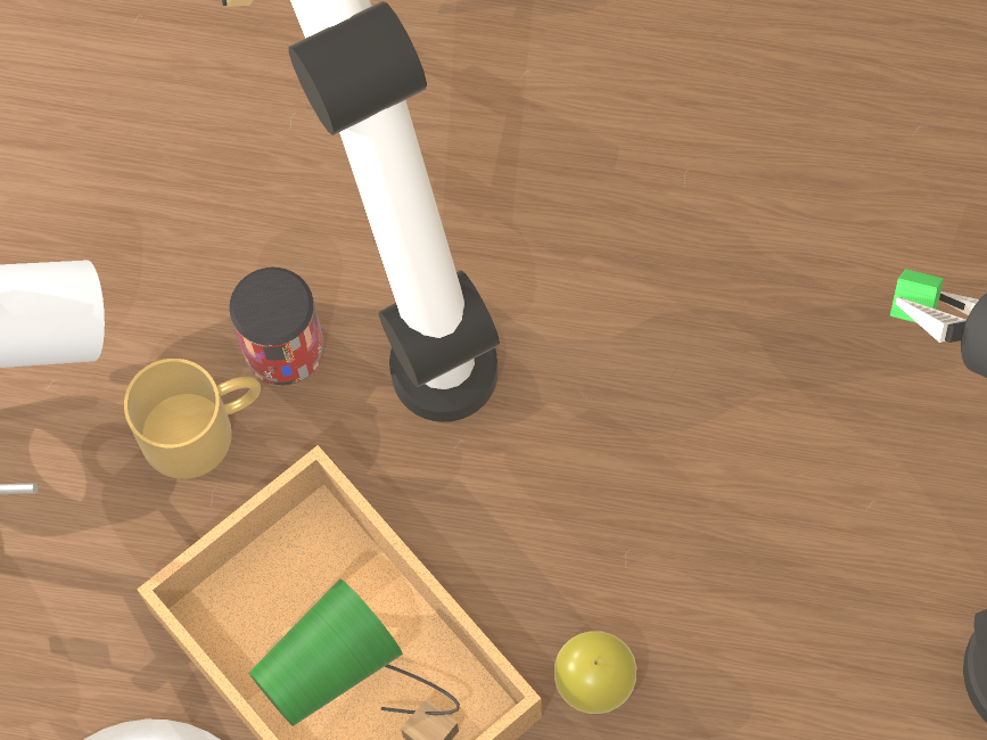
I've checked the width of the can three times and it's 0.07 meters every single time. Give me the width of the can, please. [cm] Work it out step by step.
Actual size ≈ 7.0 cm (as stated)
Answer: 7.0 cm
